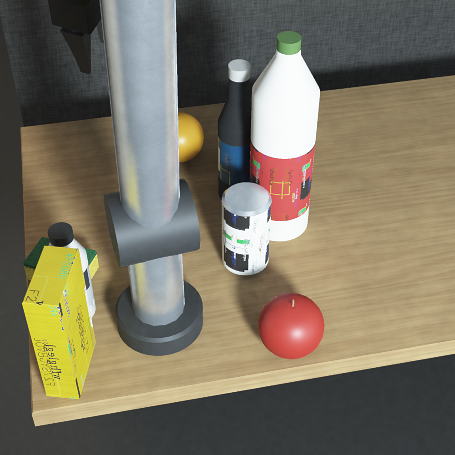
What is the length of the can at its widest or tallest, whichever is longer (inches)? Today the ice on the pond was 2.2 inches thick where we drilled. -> 5.2 inches
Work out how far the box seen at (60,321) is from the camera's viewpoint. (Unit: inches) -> 35 inches
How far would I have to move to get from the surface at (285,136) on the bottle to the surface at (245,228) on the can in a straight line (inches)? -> 5.1 inches
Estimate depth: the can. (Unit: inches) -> 42.1 inches
